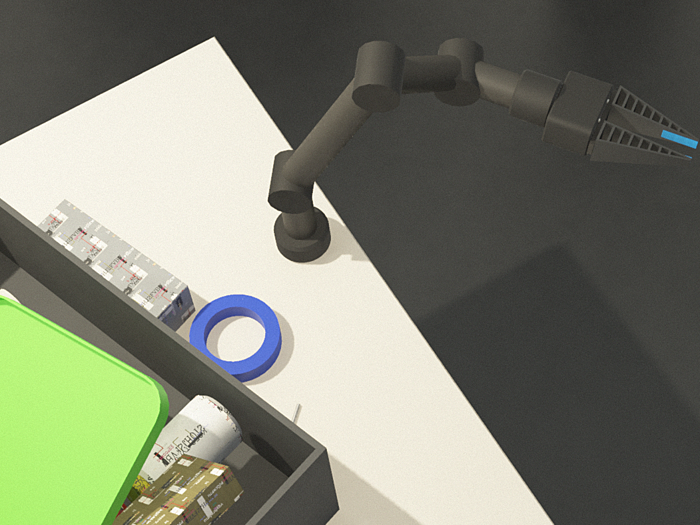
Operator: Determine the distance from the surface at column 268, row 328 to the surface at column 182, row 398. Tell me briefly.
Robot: Somewhere around 13 centimetres.
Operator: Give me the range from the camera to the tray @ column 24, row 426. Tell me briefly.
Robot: Roughly 204 centimetres from the viewpoint.
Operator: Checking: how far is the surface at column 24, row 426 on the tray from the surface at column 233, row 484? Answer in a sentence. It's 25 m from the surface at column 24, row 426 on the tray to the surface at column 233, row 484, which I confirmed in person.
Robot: It looks closer to 25 centimetres, so I'd double-check that 25 m.
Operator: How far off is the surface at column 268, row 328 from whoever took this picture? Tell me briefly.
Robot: Roughly 227 centimetres.
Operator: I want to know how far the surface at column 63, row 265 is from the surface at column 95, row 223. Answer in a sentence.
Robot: It comes to 12 centimetres.
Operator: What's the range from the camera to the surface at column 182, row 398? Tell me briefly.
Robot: Looks like 225 centimetres.
